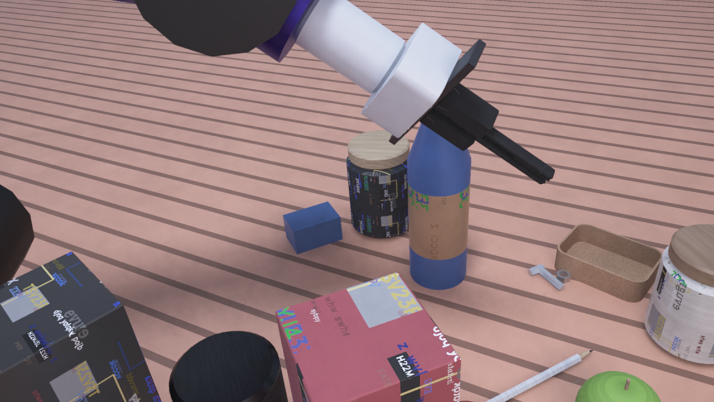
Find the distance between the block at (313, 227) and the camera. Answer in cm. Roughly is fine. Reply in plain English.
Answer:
I'd say 65 centimetres.
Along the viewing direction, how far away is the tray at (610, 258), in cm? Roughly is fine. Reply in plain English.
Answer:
61 centimetres or so.
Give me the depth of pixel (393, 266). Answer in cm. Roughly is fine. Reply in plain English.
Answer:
63 centimetres from the camera.
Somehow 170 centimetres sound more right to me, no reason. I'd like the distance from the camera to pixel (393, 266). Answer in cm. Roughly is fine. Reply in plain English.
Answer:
63 centimetres.
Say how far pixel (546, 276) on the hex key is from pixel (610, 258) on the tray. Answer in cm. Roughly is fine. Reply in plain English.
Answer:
The distance is about 8 centimetres.
